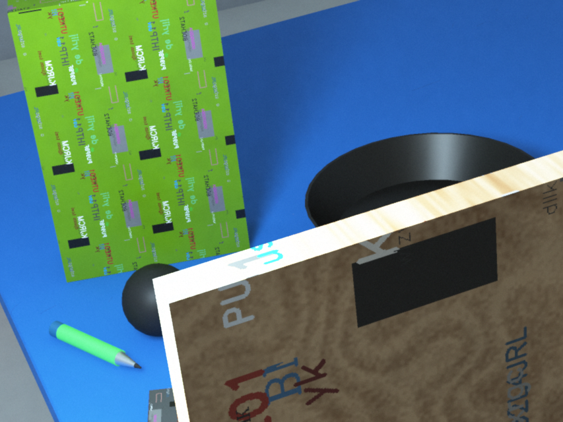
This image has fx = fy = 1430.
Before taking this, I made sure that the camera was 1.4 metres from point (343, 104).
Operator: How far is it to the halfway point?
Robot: 0.7 metres
